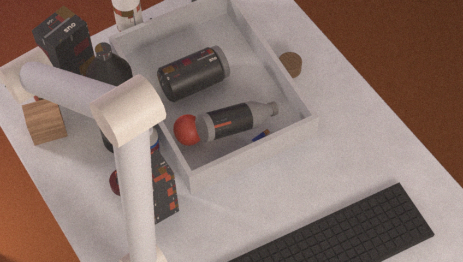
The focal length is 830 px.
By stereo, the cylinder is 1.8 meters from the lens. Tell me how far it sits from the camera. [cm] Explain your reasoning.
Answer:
Distance from the camera = 180.0 cm (your figure)
So the depth is 180.0 cm.
